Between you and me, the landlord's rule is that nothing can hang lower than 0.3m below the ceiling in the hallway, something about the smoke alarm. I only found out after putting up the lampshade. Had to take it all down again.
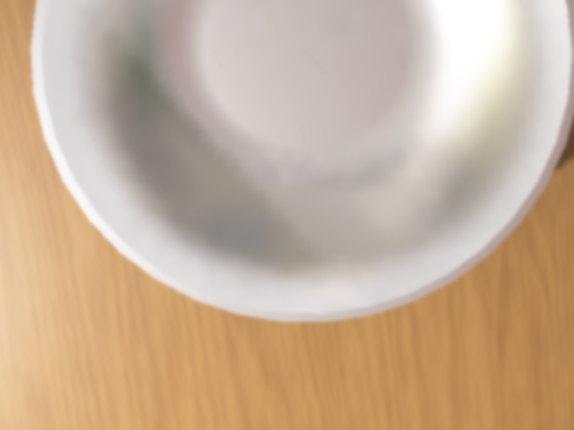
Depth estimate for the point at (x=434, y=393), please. About 0.435m
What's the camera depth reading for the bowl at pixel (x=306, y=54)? About 0.387m
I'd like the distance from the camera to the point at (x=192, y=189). About 0.395m
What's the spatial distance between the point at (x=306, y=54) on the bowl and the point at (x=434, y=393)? About 0.135m
